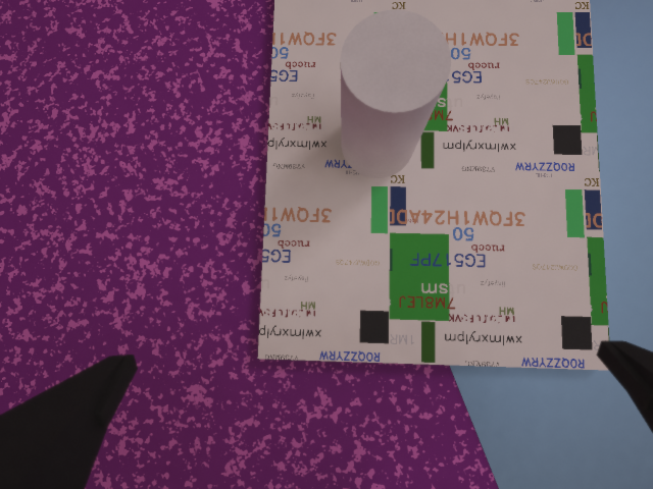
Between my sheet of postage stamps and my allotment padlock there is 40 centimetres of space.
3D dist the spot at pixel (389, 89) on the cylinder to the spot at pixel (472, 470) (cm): 17
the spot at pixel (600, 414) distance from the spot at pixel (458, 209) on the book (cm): 11.3
